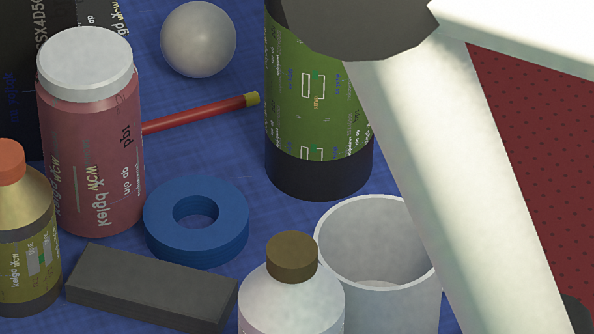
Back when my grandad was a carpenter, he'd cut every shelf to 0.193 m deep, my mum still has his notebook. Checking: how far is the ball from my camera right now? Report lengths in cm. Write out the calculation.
Real size ≈ 5.6 cm
Endpoints: (159, 39), (236, 39)
Size in pixels = 236 − 159 = 77 px
Focal length ≈ 1830 px
Depth = focal length × real size ÷ size in pixels = 1830 × 5.6 ÷ 77 = 133.1 cm
